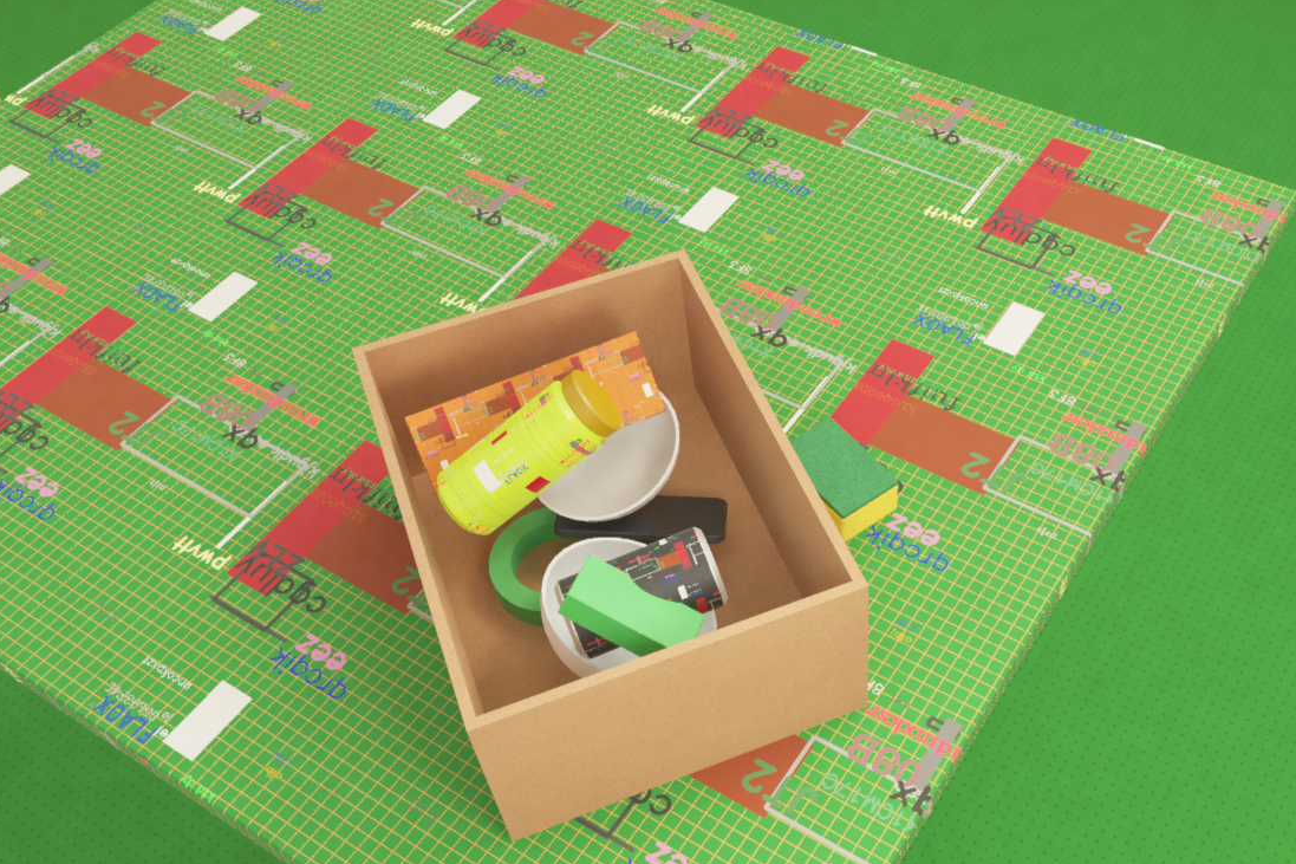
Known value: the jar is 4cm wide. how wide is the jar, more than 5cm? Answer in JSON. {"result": false}
